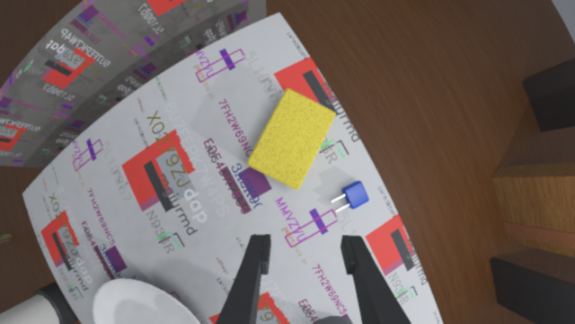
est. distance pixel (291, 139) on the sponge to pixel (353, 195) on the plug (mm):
98
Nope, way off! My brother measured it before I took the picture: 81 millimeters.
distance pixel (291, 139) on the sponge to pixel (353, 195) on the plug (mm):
81
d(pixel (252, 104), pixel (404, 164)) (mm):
893
